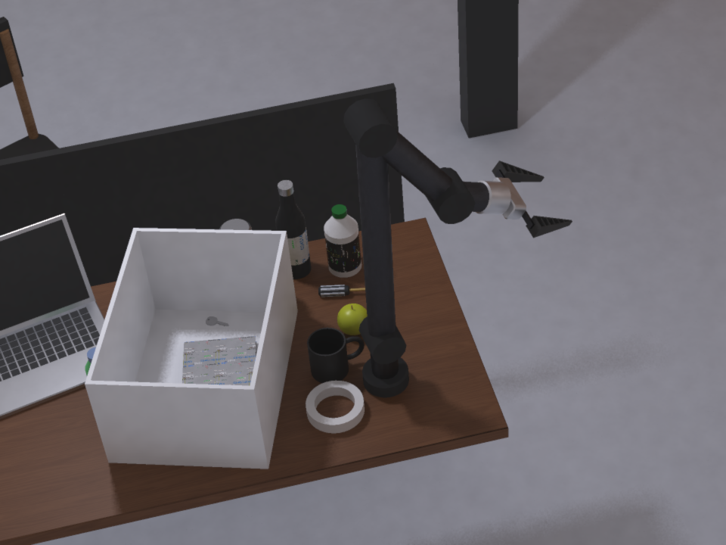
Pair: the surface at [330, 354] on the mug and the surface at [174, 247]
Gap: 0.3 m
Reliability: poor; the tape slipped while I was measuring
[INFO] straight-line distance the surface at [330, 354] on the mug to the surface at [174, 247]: 0.4 m
